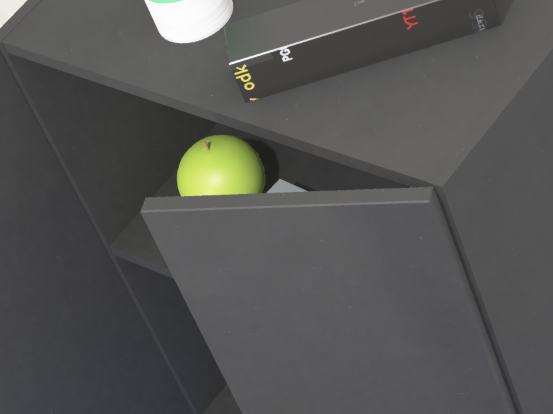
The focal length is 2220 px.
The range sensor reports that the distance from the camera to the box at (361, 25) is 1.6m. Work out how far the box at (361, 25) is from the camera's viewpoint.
1.6m

